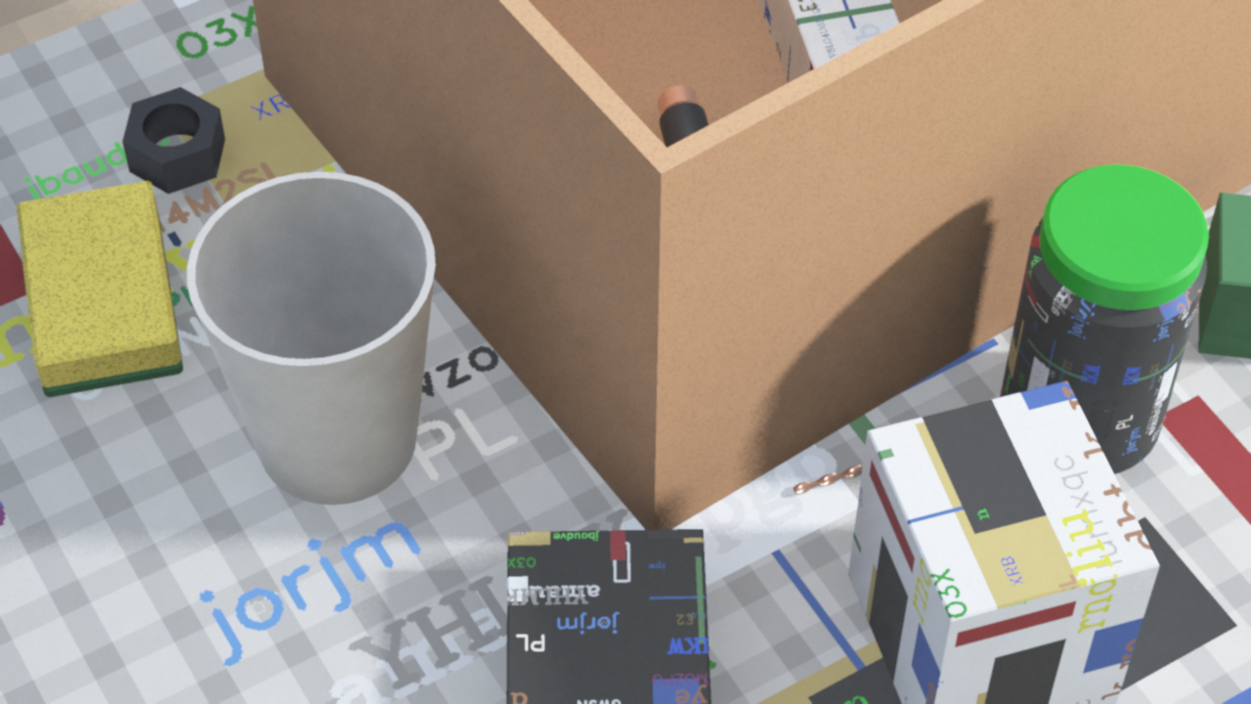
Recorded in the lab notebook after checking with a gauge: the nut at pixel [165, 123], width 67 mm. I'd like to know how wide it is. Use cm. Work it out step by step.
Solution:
Actual size = 6.7 cm (as stated)
So the width is 6.7 cm.
